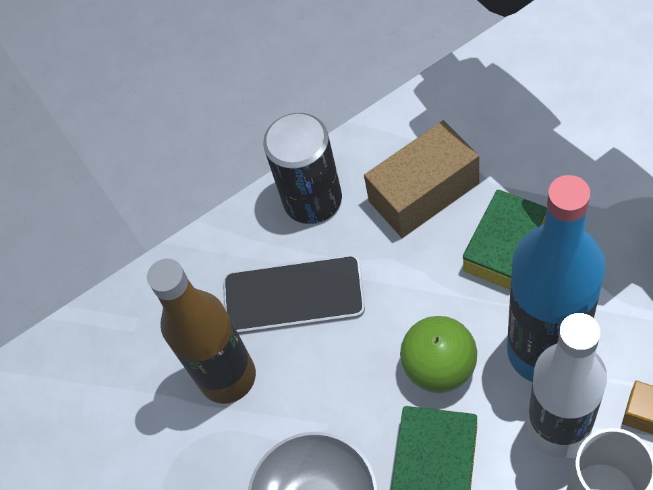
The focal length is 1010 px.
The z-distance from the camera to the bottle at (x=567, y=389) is 80.8 cm.
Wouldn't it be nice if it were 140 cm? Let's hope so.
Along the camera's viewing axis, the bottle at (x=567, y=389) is 80.8 cm out.
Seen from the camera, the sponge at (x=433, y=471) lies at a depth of 92.3 cm.
